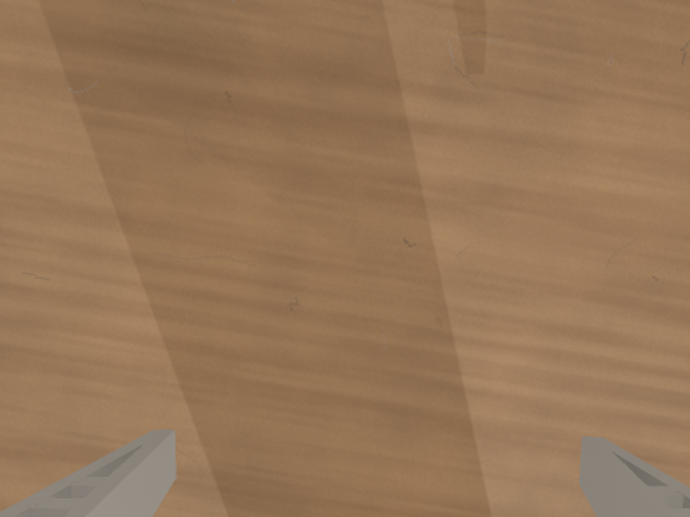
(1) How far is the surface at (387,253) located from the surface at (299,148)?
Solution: Around 4.1 cm
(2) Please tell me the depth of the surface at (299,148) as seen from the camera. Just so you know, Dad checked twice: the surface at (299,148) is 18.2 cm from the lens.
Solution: 18.2 cm
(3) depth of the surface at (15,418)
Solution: Around 20 cm
